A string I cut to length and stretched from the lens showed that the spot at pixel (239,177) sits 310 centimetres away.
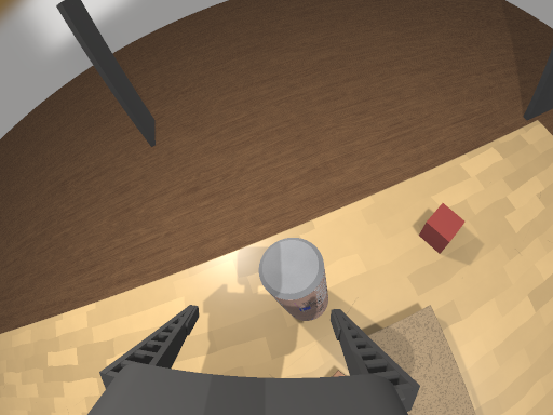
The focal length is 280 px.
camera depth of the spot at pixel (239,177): 310 centimetres
